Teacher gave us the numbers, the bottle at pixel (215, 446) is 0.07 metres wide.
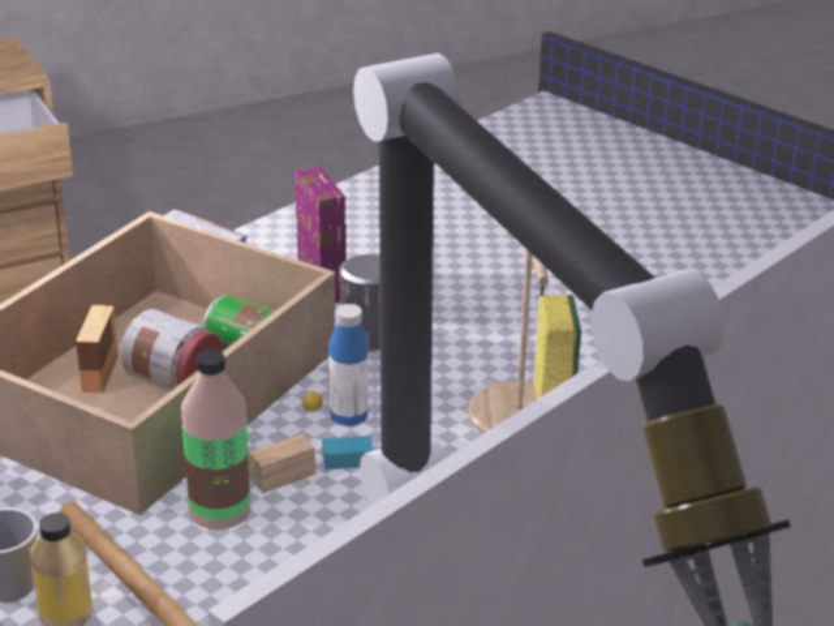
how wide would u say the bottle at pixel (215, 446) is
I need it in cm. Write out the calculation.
True size: about 7.0 cm, as given
No estimate is needed, so the answer is 7.0 cm.
